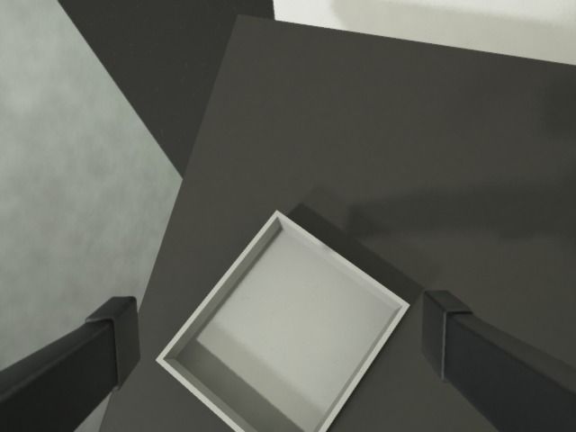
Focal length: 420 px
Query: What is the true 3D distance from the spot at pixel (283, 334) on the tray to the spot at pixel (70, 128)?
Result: As the crow flies, the spot at pixel (283, 334) on the tray to the spot at pixel (70, 128) is 399 mm.
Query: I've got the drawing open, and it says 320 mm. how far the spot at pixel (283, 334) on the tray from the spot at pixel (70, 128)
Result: A string stretched from the spot at pixel (283, 334) on the tray to the spot at pixel (70, 128) would measure 320 mm.
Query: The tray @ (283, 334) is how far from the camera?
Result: The camera sees the tray @ (283, 334) at a depth of 242 mm.
